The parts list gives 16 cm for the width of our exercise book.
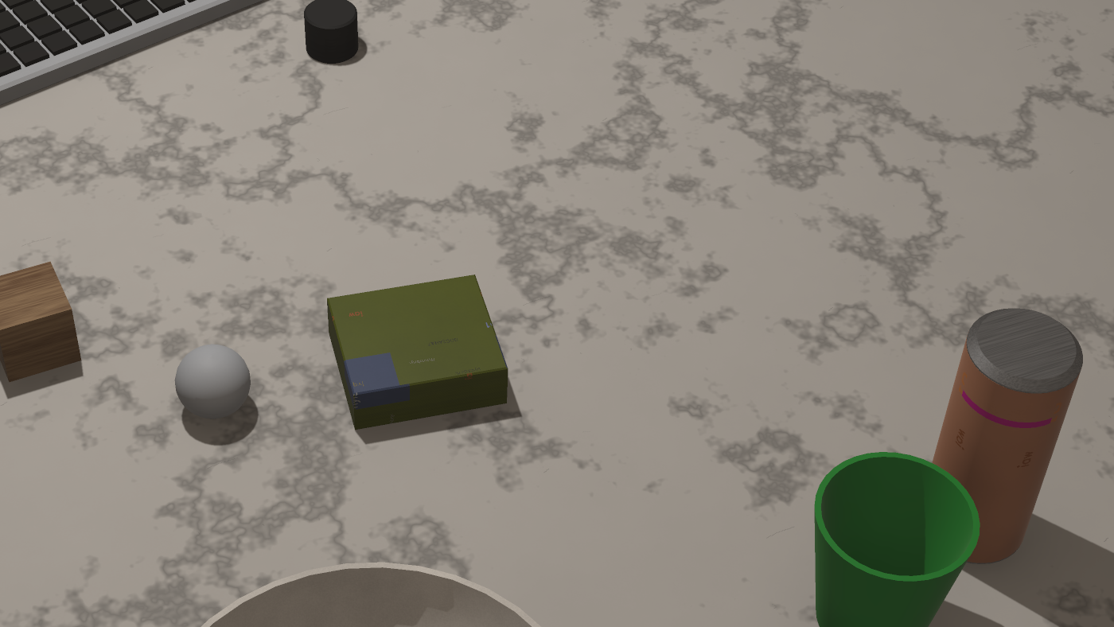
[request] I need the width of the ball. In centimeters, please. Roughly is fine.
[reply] ~4 cm
